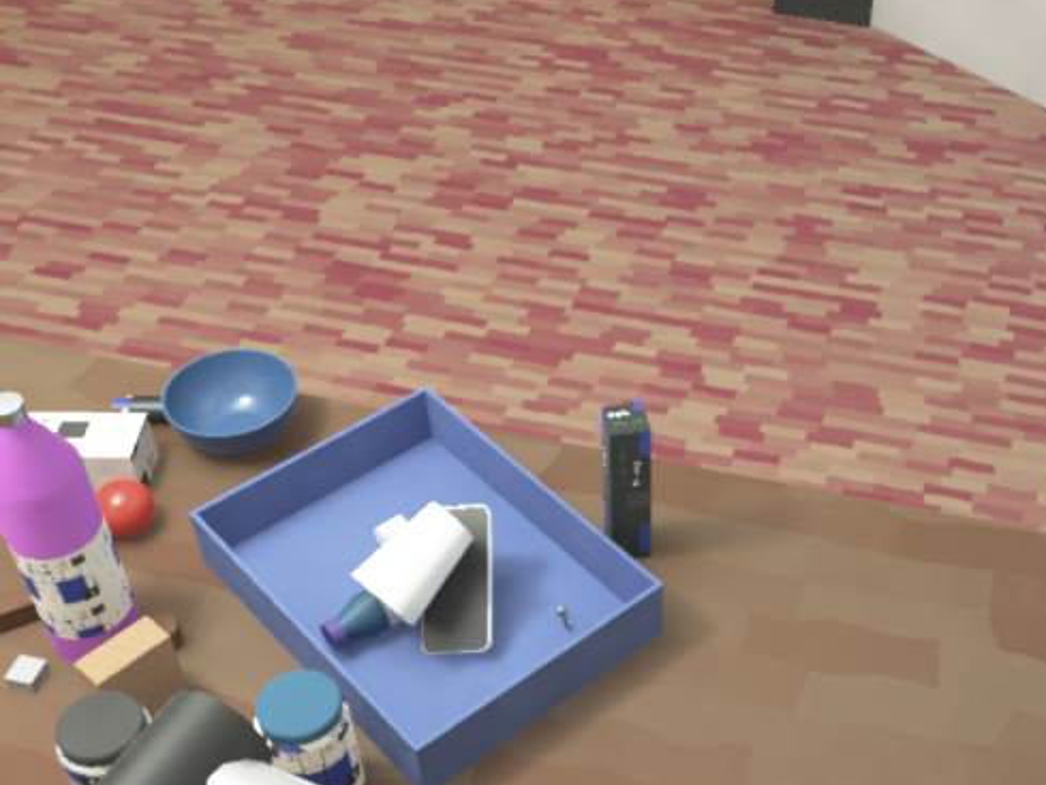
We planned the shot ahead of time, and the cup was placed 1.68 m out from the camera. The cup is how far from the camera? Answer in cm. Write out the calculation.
Depth ≈ 168.0 cm (given)
Answer: 168.0 cm
